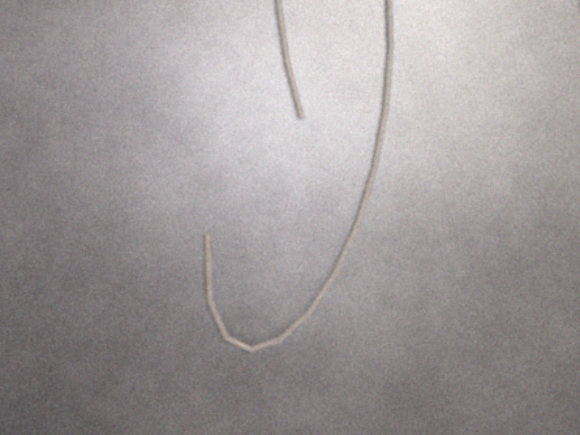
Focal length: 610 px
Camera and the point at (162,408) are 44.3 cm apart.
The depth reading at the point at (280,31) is 41.5 cm.
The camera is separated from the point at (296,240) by 43.7 cm.
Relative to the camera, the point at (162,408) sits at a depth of 44.3 cm.
